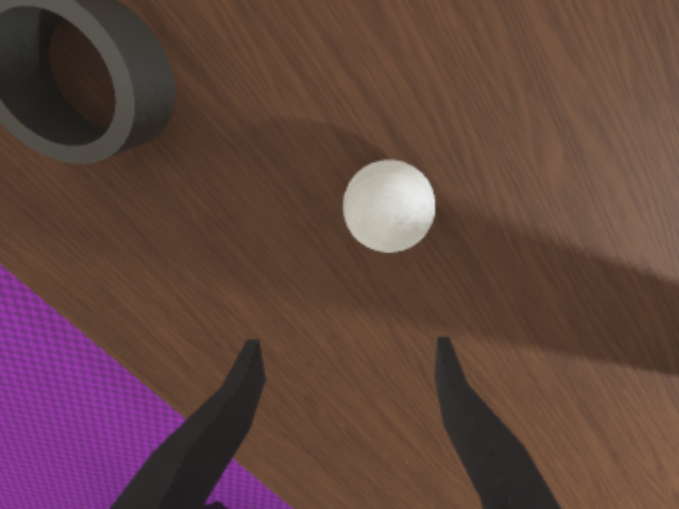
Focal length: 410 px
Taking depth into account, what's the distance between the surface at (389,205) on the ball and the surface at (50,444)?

Measured point to point, the surface at (389,205) on the ball and the surface at (50,444) are 200 centimetres apart.

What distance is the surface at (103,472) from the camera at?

The surface at (103,472) is at a depth of 173.9 centimetres.

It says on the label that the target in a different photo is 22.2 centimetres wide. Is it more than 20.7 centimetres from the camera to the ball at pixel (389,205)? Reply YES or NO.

YES

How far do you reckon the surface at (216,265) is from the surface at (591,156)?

Going straight from the surface at (216,265) to the surface at (591,156) covers 30.4 centimetres.

